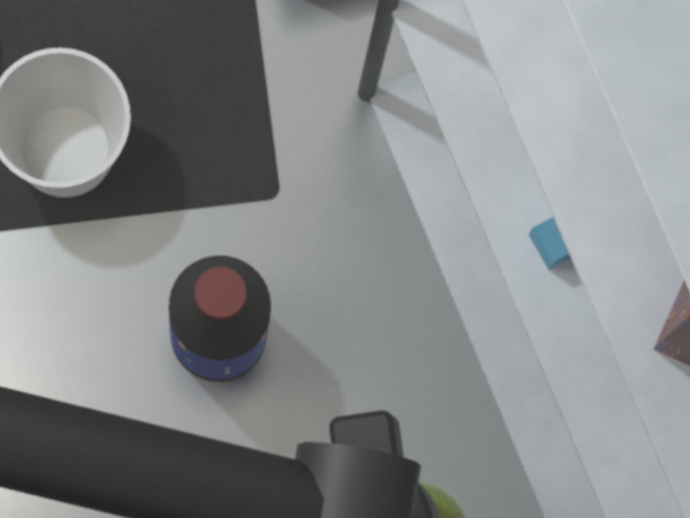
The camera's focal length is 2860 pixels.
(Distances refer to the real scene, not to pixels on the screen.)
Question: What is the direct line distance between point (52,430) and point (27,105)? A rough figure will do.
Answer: Straight line: 0.5 metres.

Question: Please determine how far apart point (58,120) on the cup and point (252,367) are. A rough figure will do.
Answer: Just about 0.2 metres.

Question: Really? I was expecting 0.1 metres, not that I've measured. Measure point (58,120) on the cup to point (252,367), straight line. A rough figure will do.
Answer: Around 0.2 metres, point to point.

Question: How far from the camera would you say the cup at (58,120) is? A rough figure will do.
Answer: That's 1.8 metres.

